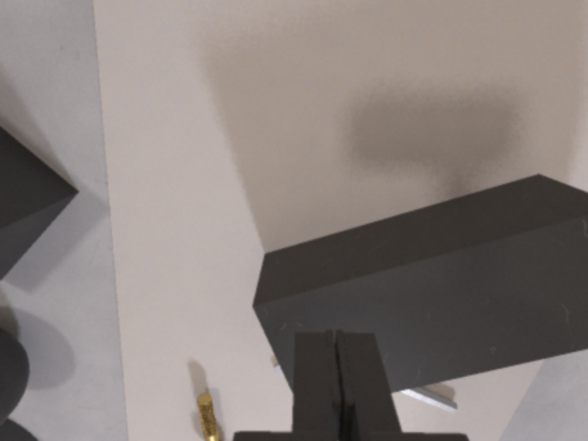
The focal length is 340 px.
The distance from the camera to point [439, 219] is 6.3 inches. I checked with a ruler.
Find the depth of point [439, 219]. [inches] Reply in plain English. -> Seen from the camera, point [439, 219] lies at a depth of 6.3 inches.
